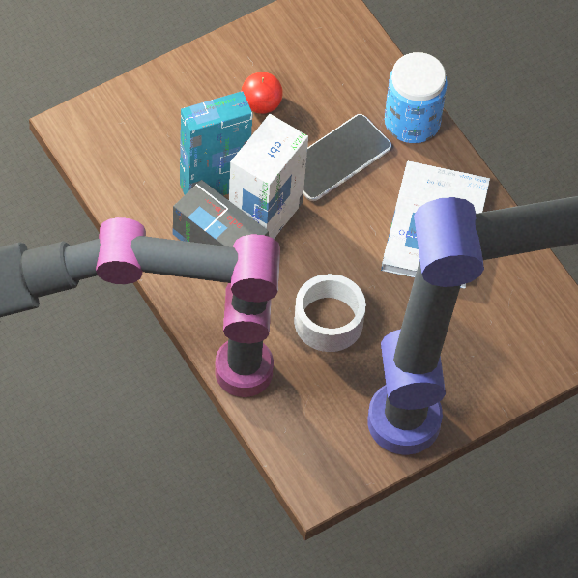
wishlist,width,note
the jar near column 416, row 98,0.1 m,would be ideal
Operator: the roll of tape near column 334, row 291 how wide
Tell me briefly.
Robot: Close to 0.09 m.
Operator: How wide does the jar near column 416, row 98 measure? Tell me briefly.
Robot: Somewhere near 0.08 m.
